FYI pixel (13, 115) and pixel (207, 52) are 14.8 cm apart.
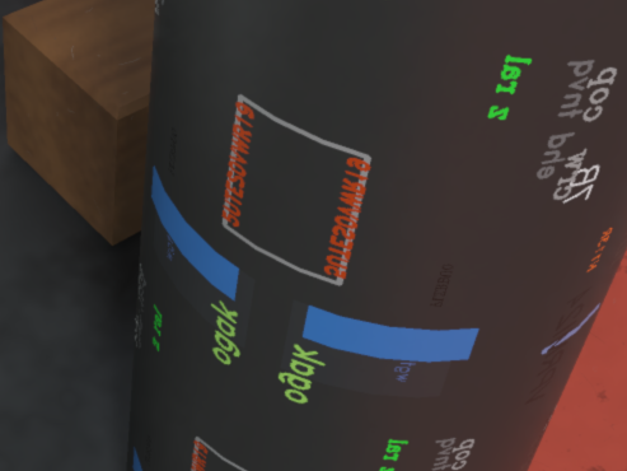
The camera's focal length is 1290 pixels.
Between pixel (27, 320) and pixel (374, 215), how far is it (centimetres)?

13.2

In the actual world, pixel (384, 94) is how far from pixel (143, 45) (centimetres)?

13.9

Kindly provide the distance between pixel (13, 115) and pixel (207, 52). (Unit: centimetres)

14.8

